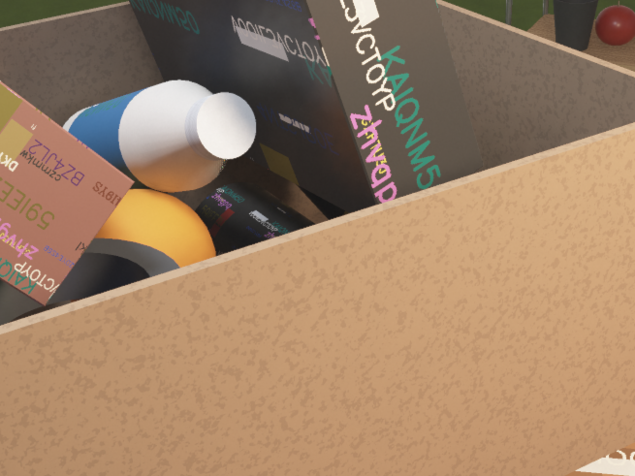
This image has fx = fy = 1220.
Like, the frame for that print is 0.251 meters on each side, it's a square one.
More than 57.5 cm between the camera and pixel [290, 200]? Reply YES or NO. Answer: YES.
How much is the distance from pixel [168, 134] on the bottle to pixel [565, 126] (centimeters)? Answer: ~19.6 cm.
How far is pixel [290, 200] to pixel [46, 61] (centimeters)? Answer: ~20.1 cm.
